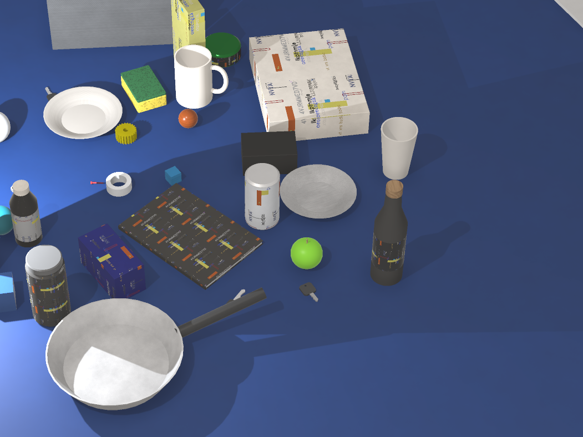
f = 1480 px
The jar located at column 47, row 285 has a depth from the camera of 2.57 m.
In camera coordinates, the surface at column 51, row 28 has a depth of 3.16 m.
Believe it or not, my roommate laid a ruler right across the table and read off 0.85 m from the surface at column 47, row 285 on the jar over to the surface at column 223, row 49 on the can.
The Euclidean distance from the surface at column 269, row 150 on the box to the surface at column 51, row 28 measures 0.63 m.
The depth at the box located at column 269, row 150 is 3.06 m.
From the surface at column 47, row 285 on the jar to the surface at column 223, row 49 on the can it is 0.85 m.
